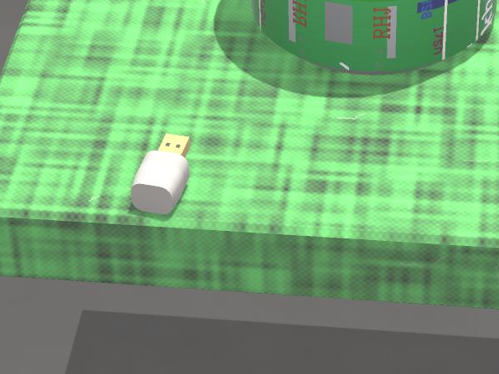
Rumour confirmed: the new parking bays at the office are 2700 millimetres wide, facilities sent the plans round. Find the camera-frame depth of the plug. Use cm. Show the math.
Real size ≈ 1.6 cm
Edges: (142, 163), (186, 184)
Size in the image = √((186 - 142)² + (184 - 163)²) = 49 px
Focal length ≈ 1940 px
Depth = focal length × real size / size in the image = 1940 × 1.6 / 49 = 63.3 cm
